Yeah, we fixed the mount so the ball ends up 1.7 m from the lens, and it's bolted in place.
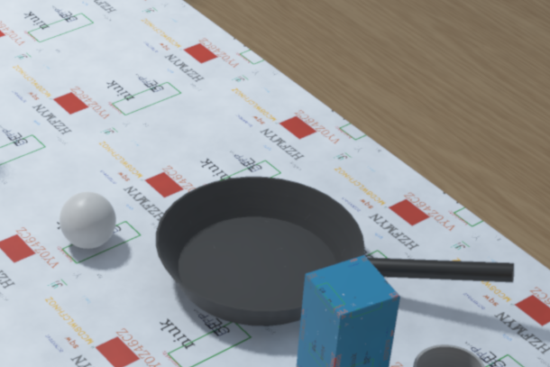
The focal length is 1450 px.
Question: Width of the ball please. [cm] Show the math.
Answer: Distance ~ 170.0 cm (your figure)
Edge pixels: (59, 220), (115, 220)
Size in the image = 115 - 59 = 56 px
Actual size = distance * size in the image / focal length = 170.0 * 56 / 1450 = 6.6 cm
